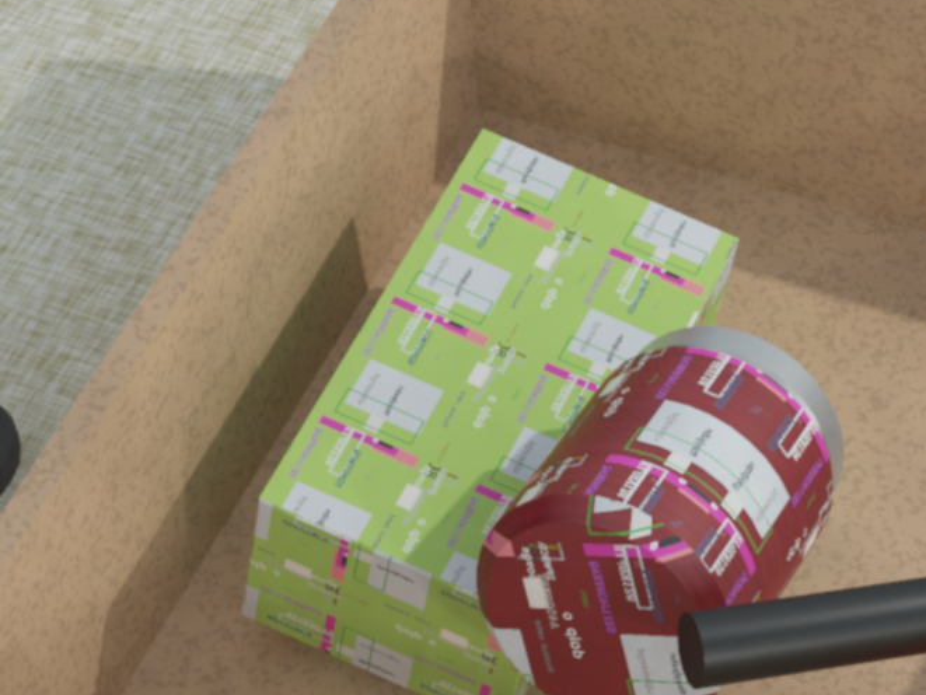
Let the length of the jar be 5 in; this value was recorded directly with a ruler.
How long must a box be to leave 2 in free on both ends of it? 9 in
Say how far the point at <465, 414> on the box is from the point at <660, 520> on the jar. 5.4 in
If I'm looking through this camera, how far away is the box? 51.6 in
